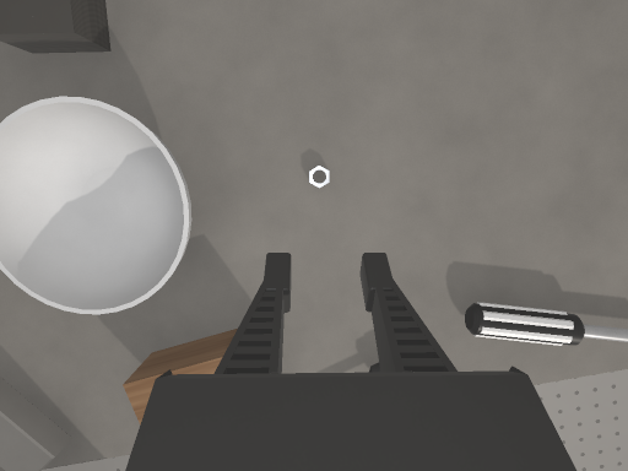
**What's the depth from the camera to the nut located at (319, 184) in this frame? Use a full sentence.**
The distance between the lens and the nut located at (319, 184) is 0.249 m.

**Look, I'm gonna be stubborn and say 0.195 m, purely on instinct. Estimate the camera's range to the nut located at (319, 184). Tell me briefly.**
The nut located at (319, 184) sits 0.249 m from the camera.

